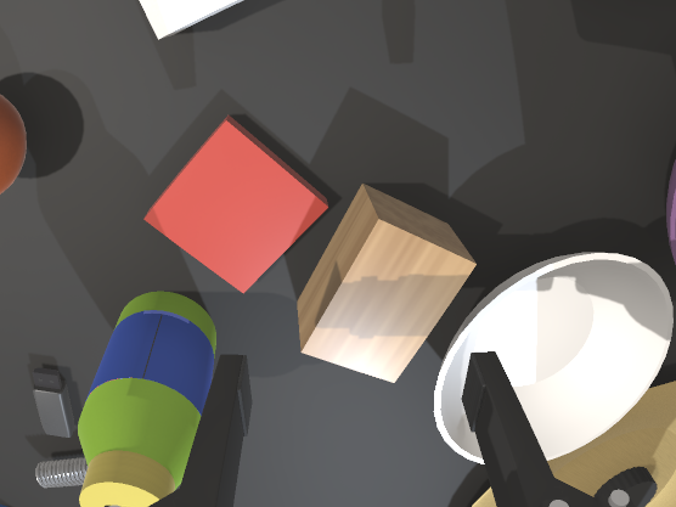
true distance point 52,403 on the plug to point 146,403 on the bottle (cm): 10.8
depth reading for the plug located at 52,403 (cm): 22.6
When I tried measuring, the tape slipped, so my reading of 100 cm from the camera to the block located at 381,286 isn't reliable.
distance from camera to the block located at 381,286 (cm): 18.4
